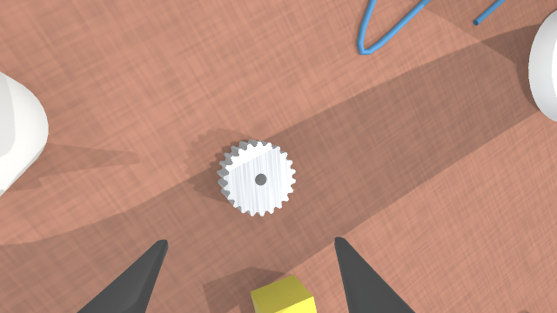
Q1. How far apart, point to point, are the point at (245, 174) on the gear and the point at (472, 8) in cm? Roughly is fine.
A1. approx 19 cm

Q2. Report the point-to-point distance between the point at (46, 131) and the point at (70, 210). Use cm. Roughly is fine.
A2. Looks like 4 cm.

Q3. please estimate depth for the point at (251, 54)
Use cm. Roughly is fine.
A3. Around 20 cm.

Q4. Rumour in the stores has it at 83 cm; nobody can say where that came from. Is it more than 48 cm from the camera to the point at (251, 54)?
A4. No

